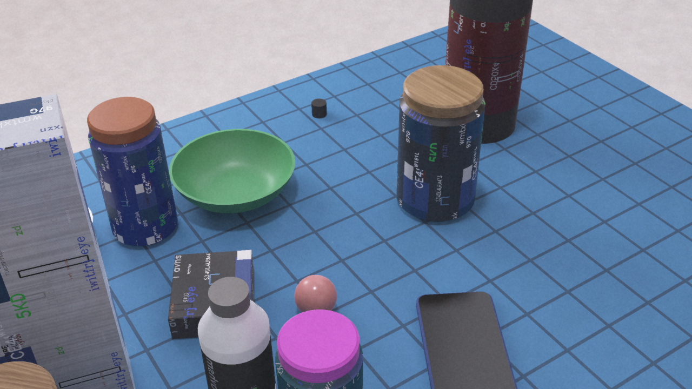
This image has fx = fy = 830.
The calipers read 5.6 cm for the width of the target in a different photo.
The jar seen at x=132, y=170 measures 6.4 cm across.
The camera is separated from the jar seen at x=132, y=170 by 77.1 cm.
